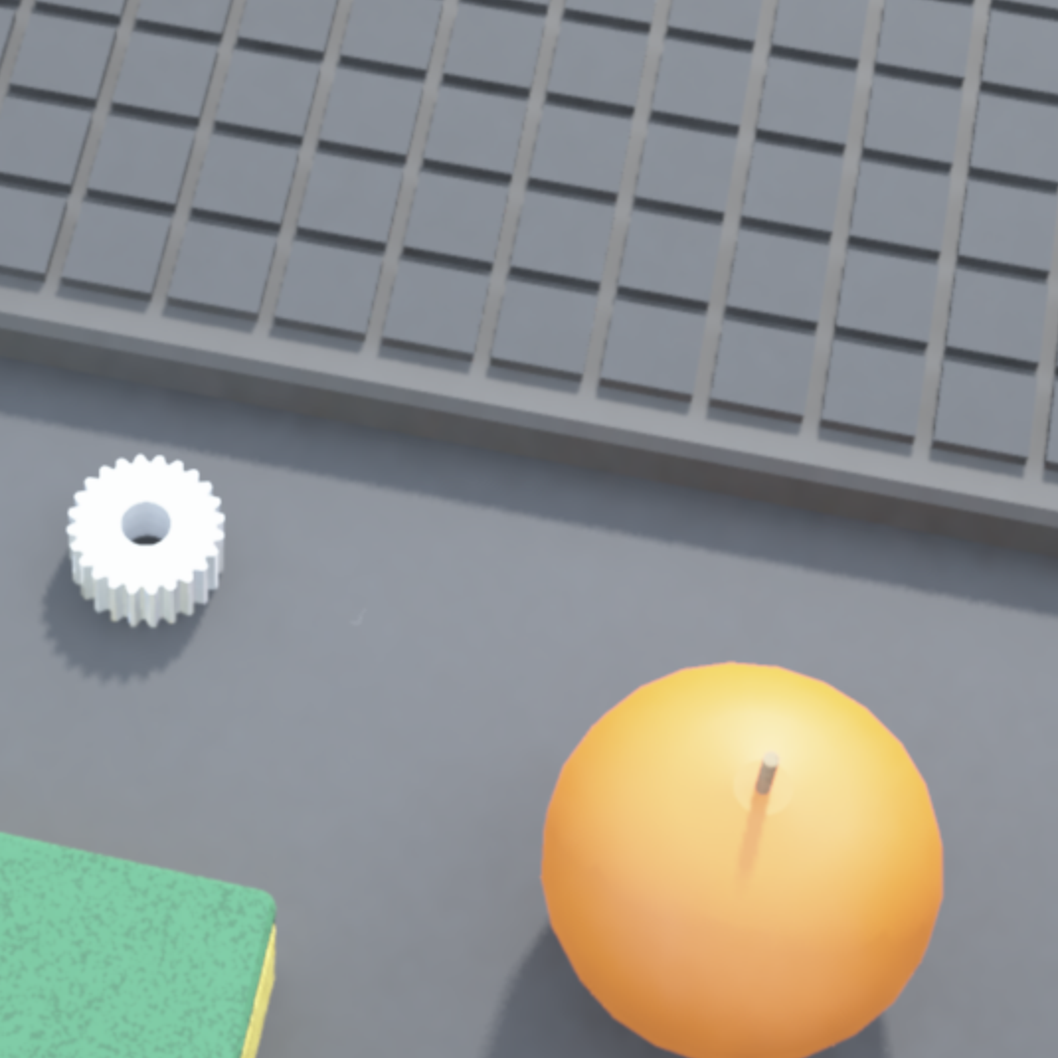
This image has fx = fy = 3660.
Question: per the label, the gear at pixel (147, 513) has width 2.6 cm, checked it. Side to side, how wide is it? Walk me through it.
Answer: Real size: about 2.6 cm (as stated)
Answer: 2.6 cm
